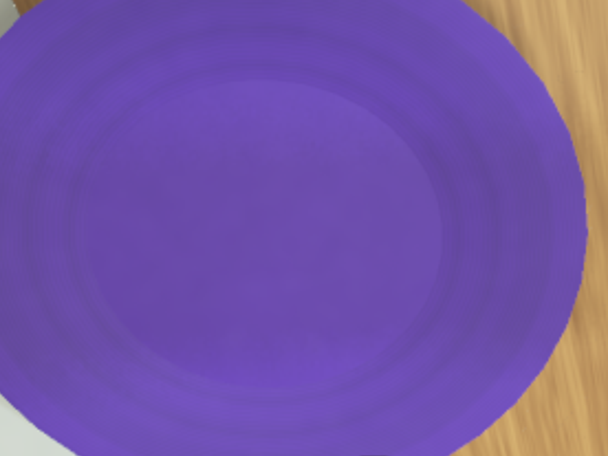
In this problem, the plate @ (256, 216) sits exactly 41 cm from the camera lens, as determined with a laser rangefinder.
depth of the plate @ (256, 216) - 41 cm
